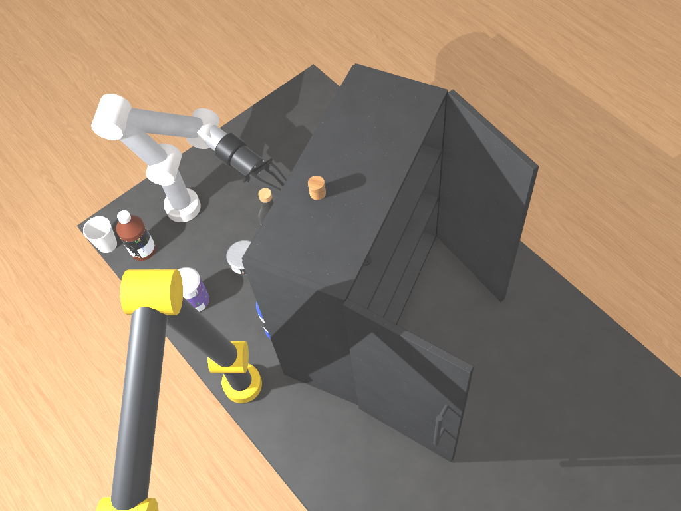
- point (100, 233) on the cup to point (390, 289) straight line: 2.7ft.
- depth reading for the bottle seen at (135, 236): 6.3ft.
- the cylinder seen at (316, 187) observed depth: 4.5ft.
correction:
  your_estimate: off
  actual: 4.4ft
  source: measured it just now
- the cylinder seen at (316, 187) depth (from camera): 4.4ft.
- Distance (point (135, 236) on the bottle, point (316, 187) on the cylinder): 2.3ft.
